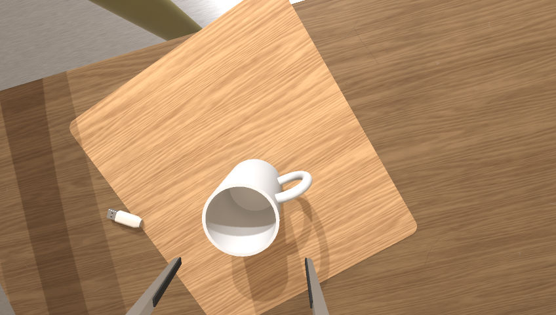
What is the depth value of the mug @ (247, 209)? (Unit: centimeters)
34.8 cm
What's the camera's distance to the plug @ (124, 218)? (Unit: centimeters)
35 cm
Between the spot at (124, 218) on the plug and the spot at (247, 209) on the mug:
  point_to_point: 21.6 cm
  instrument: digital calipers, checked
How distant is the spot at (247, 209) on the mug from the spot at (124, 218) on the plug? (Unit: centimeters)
21.6 cm
